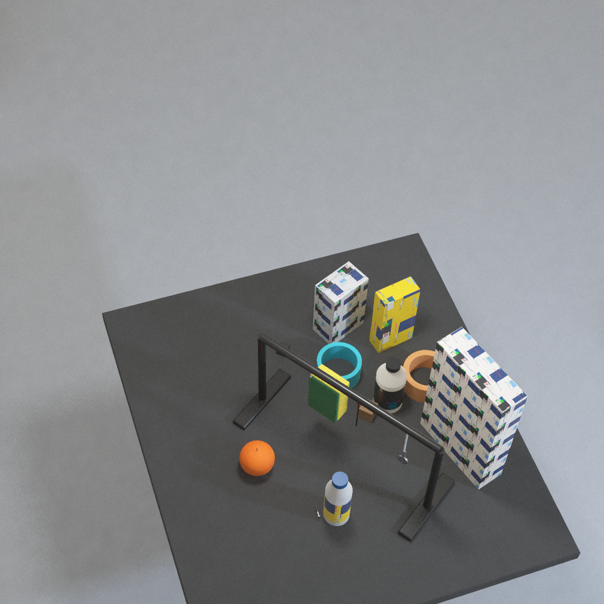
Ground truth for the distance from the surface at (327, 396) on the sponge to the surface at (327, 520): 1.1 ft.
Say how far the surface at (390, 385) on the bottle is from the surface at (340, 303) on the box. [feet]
0.9

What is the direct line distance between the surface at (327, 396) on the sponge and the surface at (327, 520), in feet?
1.1

